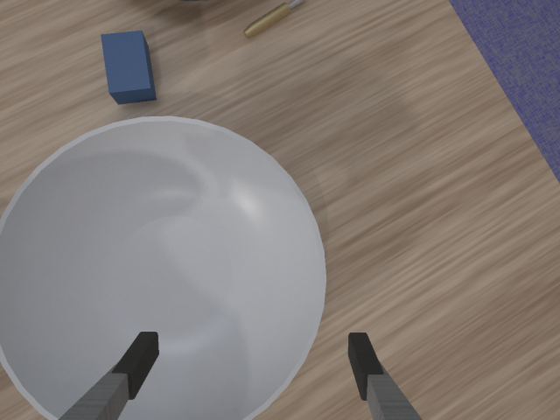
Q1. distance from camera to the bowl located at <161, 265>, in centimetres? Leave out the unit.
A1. 26.9

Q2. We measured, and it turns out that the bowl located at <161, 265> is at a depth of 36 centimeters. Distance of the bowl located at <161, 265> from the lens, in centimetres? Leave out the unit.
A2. 36

